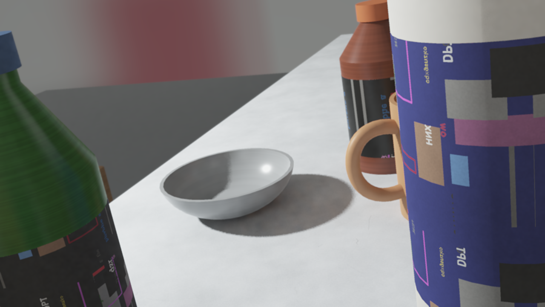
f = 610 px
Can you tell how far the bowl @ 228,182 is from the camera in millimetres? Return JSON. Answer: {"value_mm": 528}
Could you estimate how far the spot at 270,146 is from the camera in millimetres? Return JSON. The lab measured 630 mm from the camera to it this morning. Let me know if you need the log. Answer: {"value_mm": 630}
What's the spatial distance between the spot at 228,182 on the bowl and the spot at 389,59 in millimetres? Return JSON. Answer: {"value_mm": 173}
